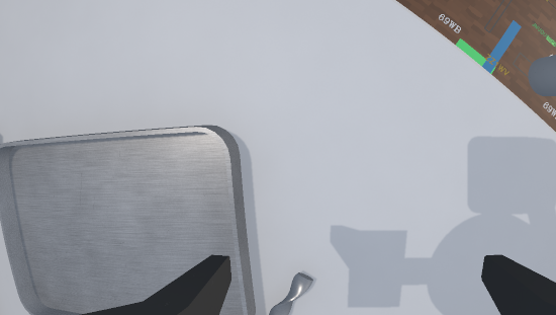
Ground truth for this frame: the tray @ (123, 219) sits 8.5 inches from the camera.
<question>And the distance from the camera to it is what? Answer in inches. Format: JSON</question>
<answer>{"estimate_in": 8.5}</answer>
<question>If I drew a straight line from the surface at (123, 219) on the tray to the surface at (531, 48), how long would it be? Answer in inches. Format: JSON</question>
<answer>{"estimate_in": 34.5}</answer>
